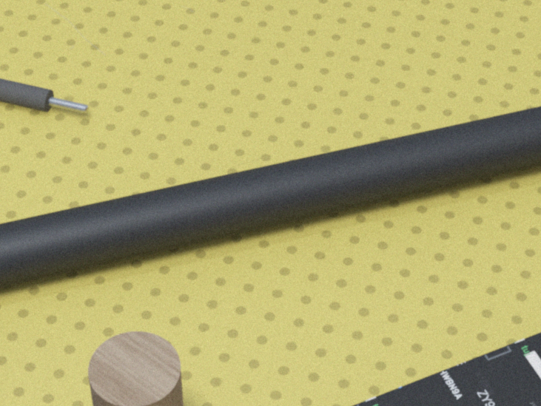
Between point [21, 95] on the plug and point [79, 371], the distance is 14.4 cm.
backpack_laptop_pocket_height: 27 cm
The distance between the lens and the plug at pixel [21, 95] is 65.4 cm.
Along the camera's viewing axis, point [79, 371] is 56.8 cm out.
